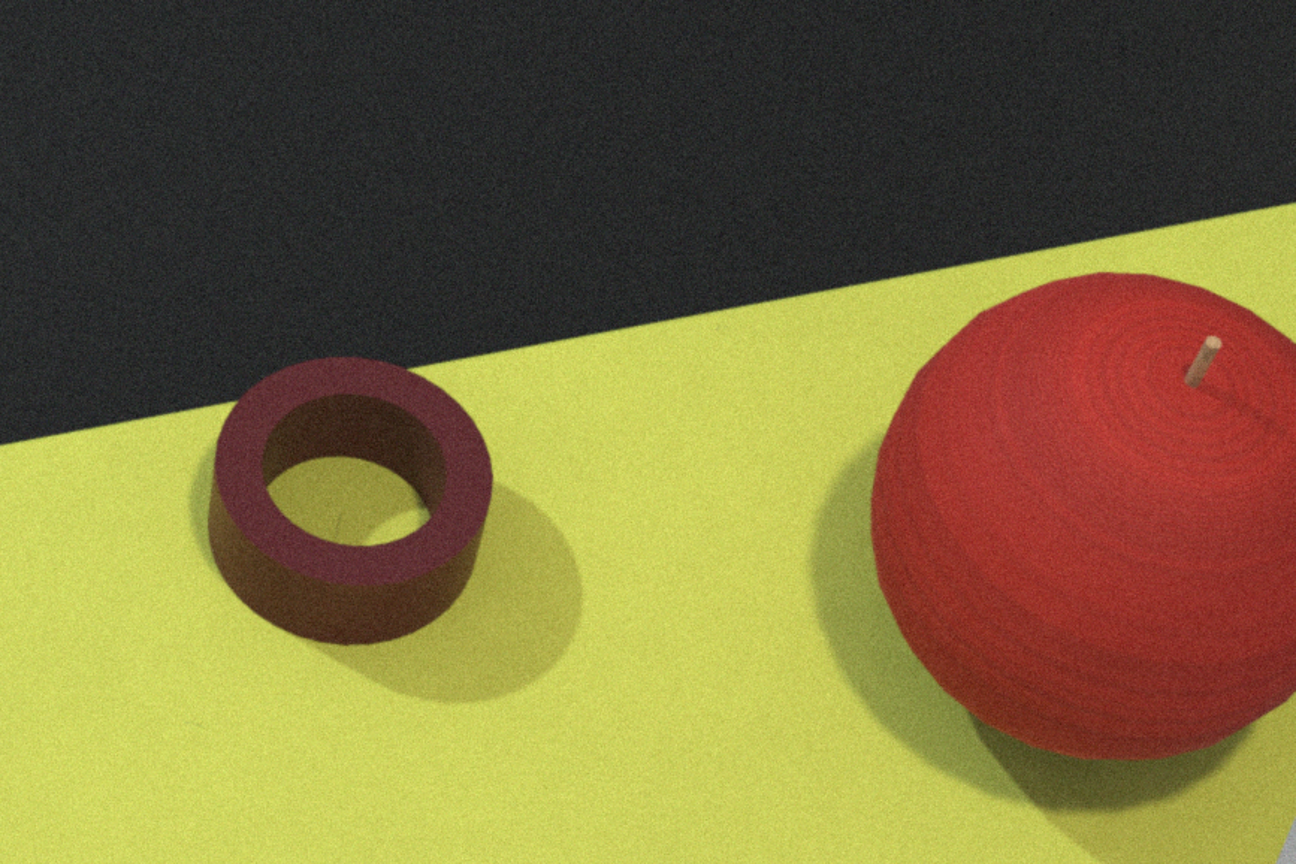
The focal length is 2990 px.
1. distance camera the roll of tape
53.2 cm
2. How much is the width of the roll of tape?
4.7 cm
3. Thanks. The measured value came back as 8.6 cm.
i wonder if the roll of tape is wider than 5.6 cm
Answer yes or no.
yes
